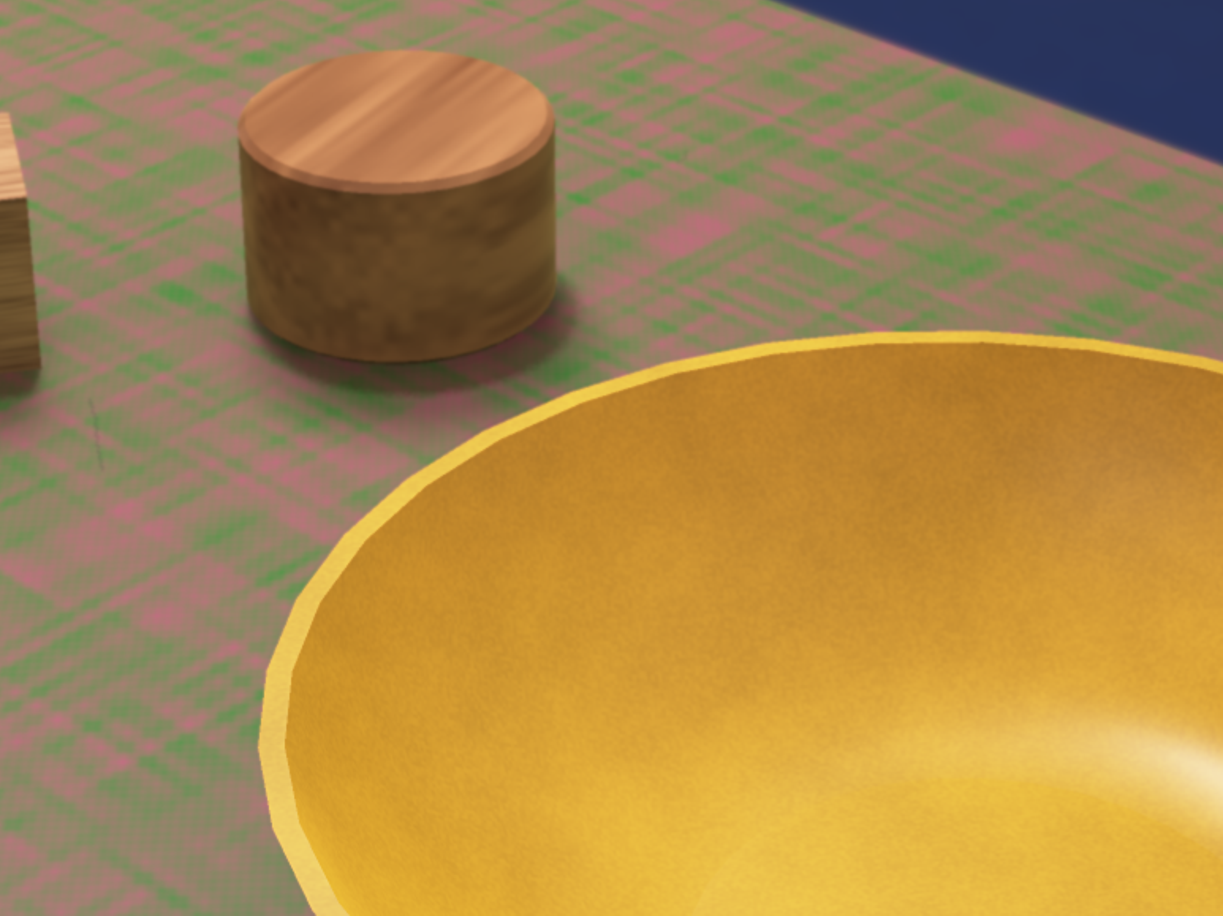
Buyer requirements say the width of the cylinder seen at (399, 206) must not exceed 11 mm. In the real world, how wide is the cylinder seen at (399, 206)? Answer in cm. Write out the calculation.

Depth: about 56.4 cm
Endpoints: (242, 209), (553, 205)
Size in pixels = sqrt((553 - 242)^2 + (209 - 205)^2) = 311 px
Focal length: about 3480 px
Actual size = depth * size in pixels / focal length = 56.4 * 311 / 3480 = 5.0 cm
